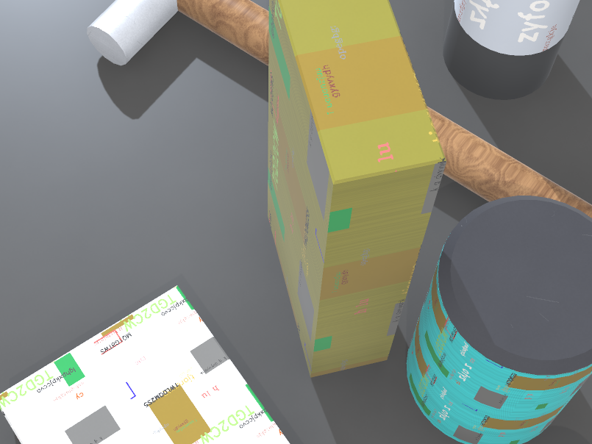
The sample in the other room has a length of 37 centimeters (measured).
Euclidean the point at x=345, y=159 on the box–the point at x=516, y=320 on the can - 10.4 centimeters
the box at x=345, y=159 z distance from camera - 33.5 centimeters
